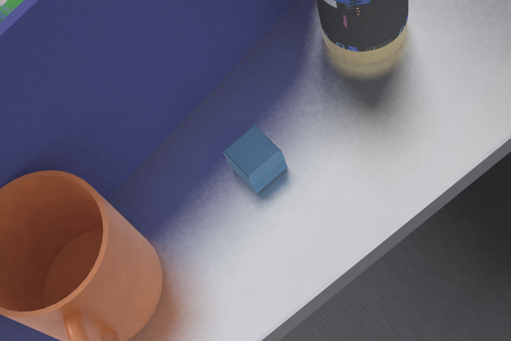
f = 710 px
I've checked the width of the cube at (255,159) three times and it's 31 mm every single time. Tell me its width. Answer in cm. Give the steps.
Real span = 3.1 cm (as stated)
So the width is 3.1 cm.
